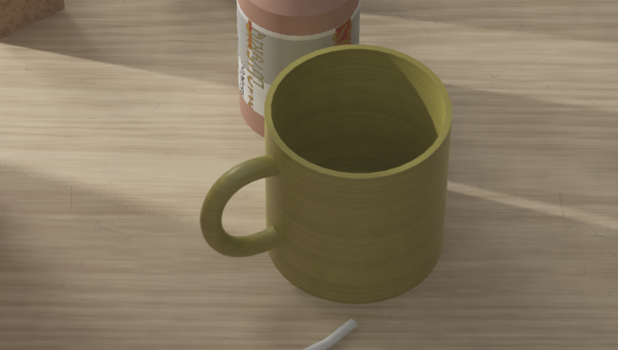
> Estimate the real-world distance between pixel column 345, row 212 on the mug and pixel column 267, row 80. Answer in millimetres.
113
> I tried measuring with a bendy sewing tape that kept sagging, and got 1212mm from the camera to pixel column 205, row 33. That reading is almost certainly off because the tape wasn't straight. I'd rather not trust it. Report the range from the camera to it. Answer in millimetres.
1187
